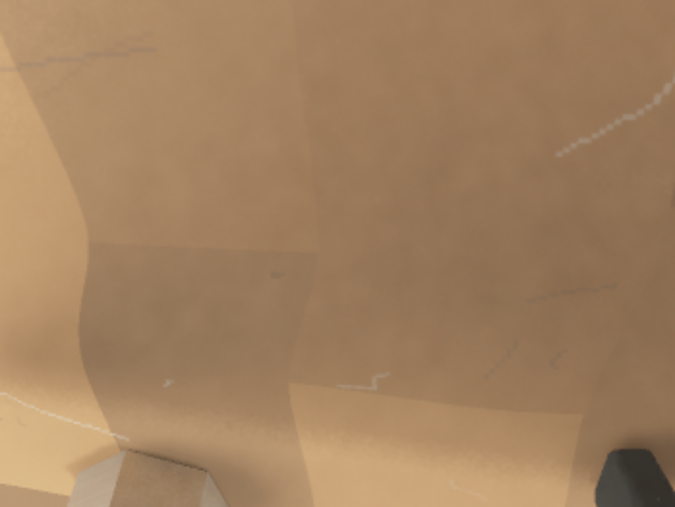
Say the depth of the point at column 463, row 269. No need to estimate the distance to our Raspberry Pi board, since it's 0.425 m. The point at column 463, row 269 has a depth from the camera of 0.111 m.
